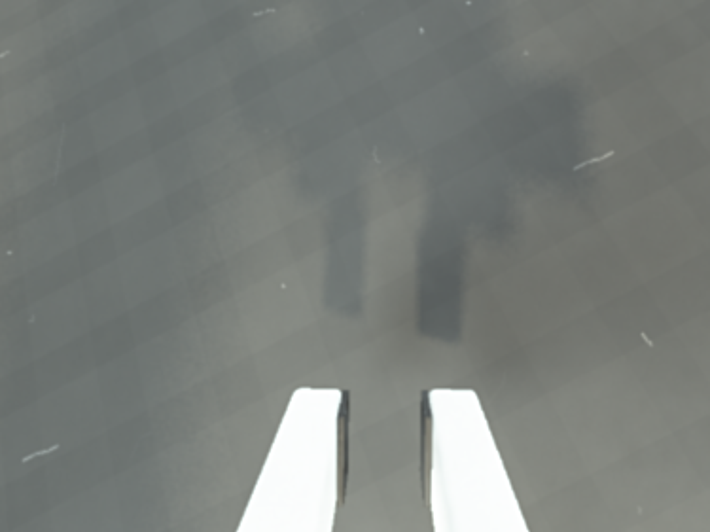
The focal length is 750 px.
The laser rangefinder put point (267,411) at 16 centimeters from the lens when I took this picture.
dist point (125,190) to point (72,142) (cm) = 2.9
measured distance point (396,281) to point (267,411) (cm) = 3.8
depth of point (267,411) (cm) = 16
